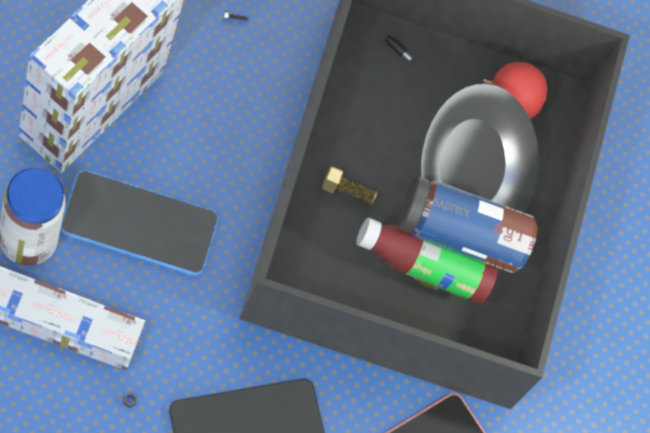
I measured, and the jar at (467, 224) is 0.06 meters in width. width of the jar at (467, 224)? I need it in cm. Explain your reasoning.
Physical size: about 6.0 cm (as stated)
So the width is 6.0 cm.
